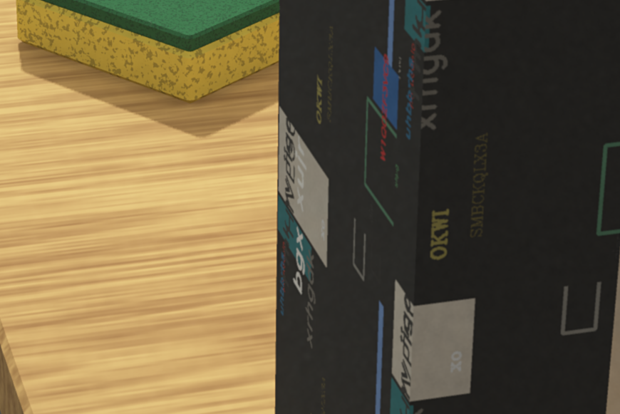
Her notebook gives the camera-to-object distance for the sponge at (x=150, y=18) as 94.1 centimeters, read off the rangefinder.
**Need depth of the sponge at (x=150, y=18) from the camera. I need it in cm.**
94.1

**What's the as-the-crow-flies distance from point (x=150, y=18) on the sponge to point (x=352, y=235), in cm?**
40.4

